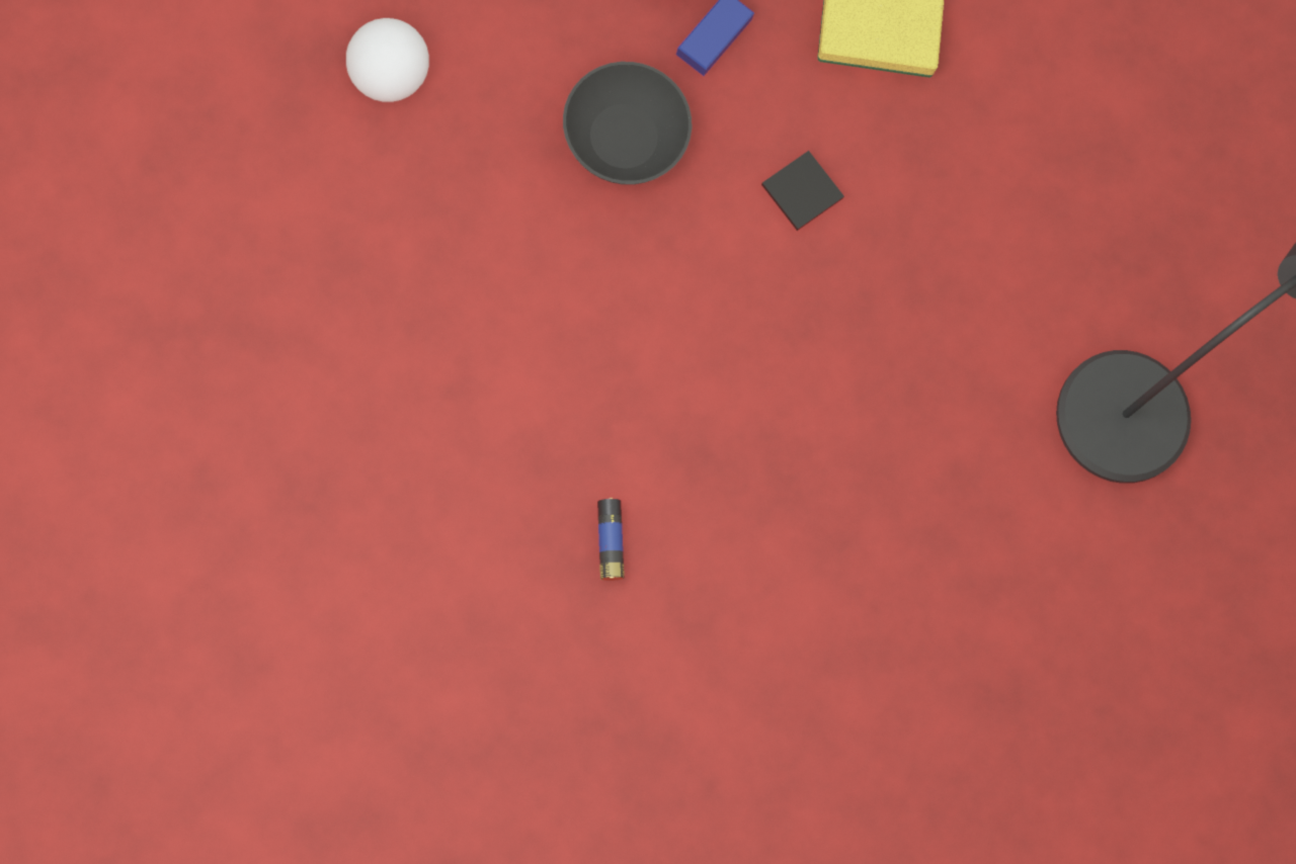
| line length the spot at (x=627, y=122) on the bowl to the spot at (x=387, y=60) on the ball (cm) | 23 |
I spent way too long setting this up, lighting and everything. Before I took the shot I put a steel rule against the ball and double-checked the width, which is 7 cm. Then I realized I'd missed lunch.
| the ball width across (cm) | 7 |
